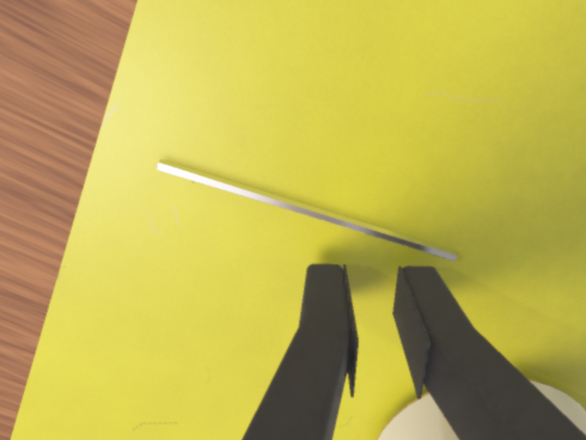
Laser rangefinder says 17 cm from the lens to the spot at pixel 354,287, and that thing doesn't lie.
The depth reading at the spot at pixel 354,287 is 17 cm.
